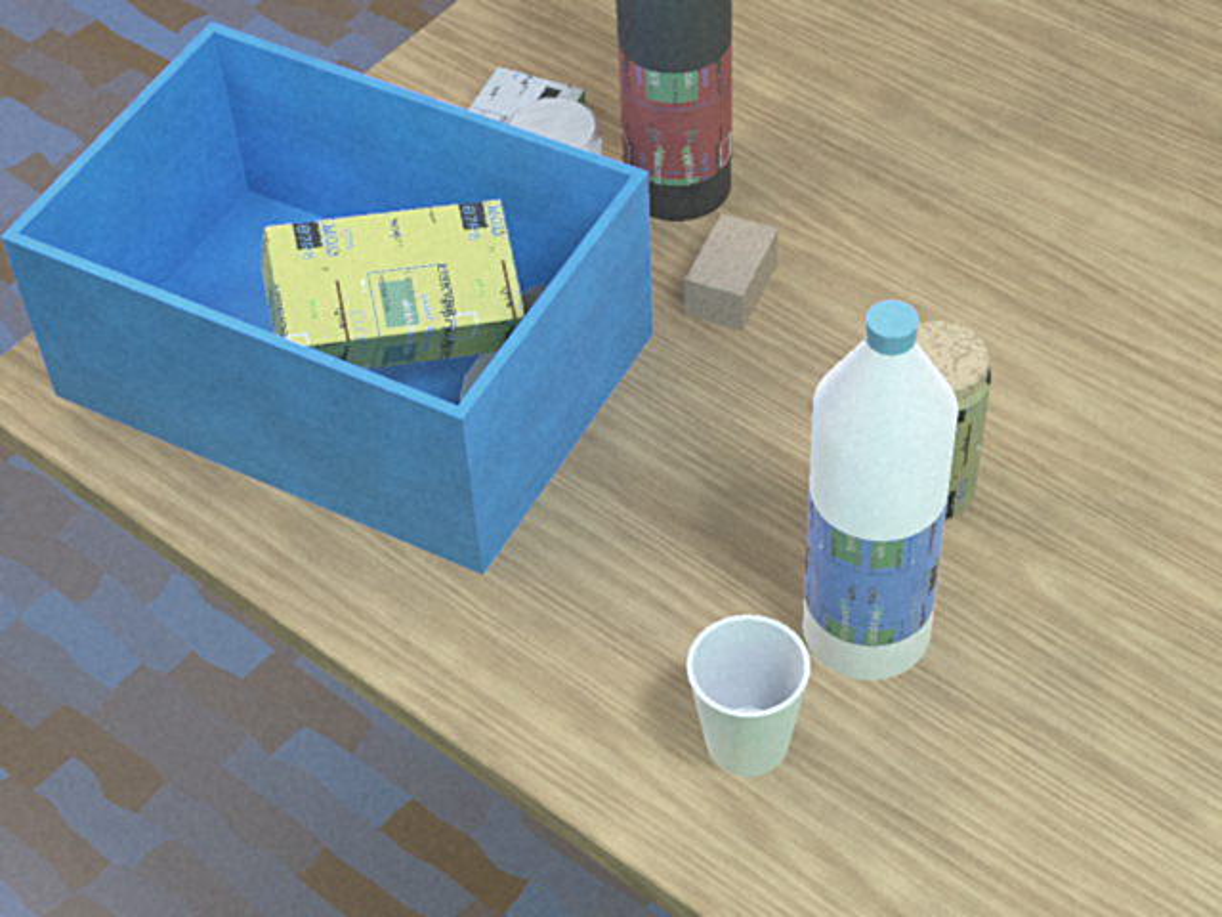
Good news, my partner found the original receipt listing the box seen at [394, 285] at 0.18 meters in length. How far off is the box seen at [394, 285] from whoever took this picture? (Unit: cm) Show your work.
Physical size ≈ 18.0 cm, as given
Endpoints: (270, 303), (514, 274)
Size in pixels = √((514 - 270)² + (303 - 274)²) = 246 px
Focal length ≈ 2280 px
Distance = focal length × physical size / size in pixels = 2280 × 18.0 / 246 = 166.8 cm
